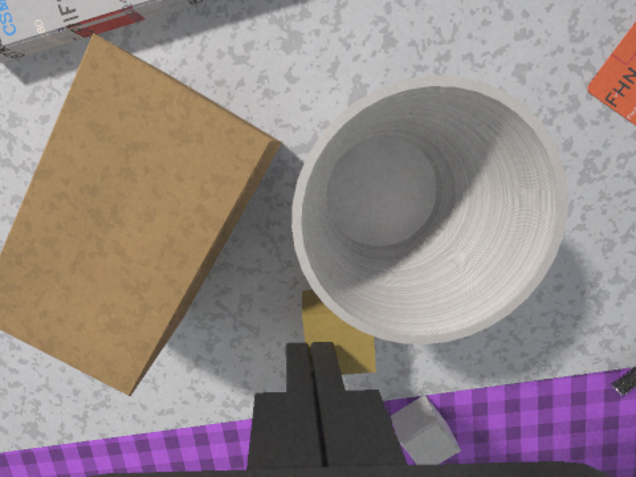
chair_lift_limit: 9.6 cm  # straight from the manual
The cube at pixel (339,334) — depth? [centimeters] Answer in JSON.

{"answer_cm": 18.1}

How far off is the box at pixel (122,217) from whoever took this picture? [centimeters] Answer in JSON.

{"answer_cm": 12.6}

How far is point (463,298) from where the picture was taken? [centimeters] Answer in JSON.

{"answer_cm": 14.6}

